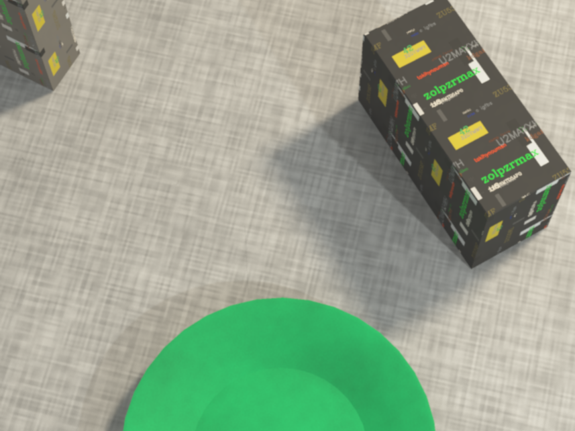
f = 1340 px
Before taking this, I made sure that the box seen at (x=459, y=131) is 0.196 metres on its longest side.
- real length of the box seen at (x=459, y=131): 0.196 metres
